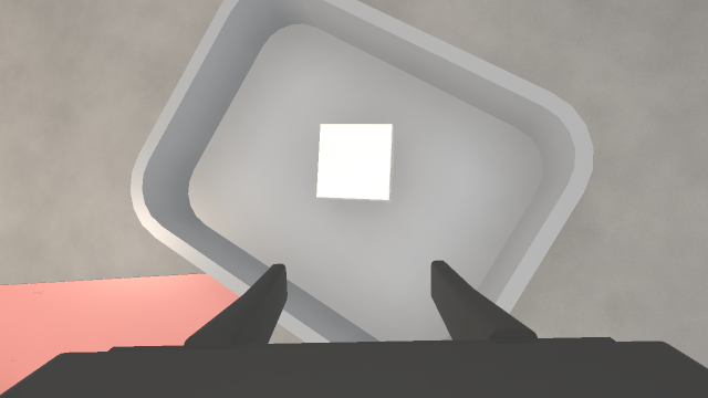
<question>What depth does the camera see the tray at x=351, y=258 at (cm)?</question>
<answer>approx. 21.3 centimetres</answer>
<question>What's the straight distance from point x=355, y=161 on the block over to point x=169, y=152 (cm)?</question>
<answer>approx. 11.1 centimetres</answer>
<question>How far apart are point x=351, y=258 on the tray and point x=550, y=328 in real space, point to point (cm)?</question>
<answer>approx. 11.9 centimetres</answer>
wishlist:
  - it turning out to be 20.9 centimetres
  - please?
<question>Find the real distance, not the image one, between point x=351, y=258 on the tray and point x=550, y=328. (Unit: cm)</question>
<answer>approx. 11.9 centimetres</answer>
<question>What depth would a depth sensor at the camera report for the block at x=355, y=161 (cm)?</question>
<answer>approx. 19.3 centimetres</answer>
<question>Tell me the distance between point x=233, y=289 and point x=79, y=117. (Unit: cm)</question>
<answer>approx. 19.2 centimetres</answer>
